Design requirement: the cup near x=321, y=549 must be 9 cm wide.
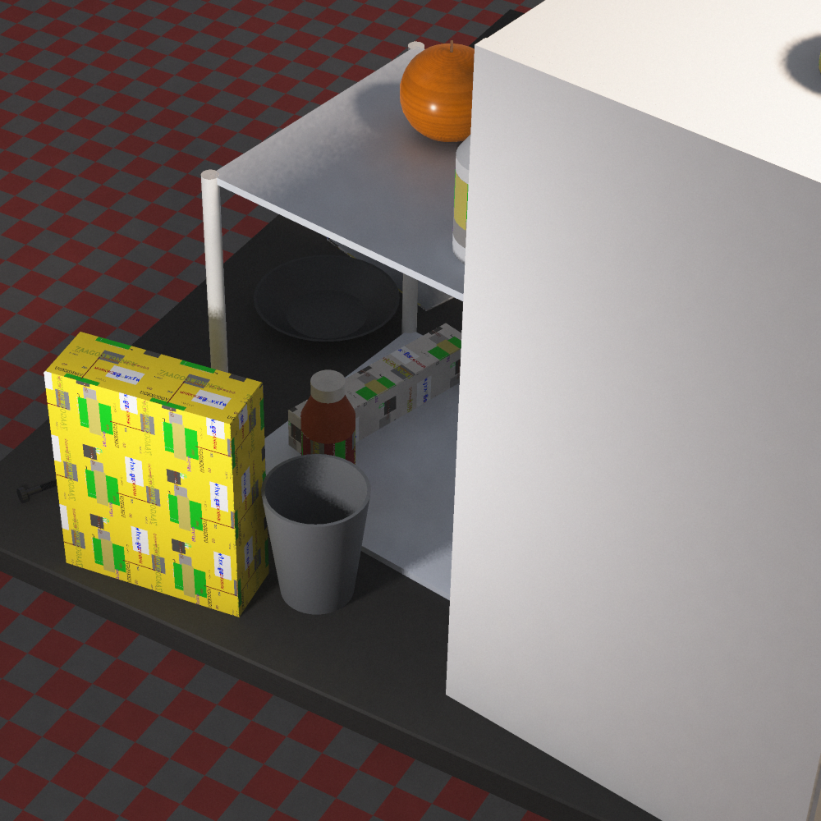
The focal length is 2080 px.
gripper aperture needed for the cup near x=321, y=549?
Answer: approximately 8 cm
